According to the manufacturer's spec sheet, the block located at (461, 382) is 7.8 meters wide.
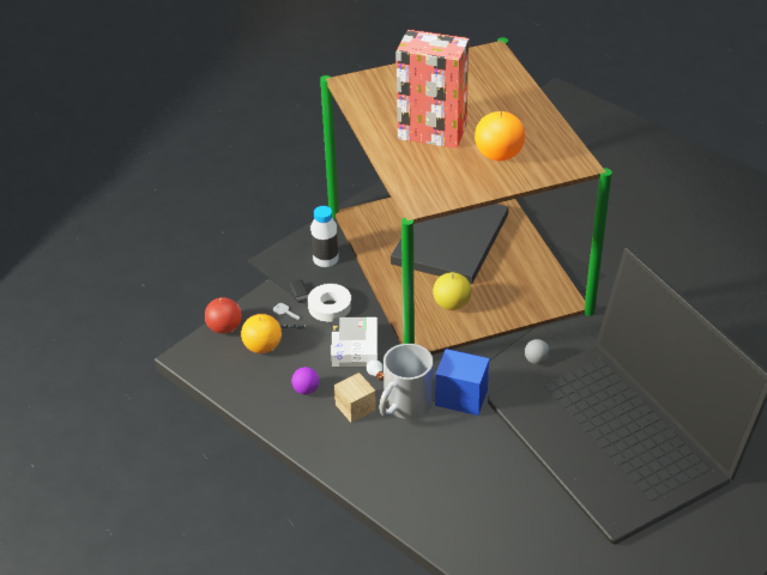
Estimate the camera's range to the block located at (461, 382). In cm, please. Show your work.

7.8 meters can't be right, so I'll go by the picture.
True size: about 8.2 cm
Edges: (435, 376), (486, 387)
Size in pixels = sqrt((486 - 435)^2 + (387 - 376)^2) = 52 px
Focal length: about 1310 px
Depth = focal length * true size / size in pixels = 1310 * 8.2 / 52 = 206.6 cm
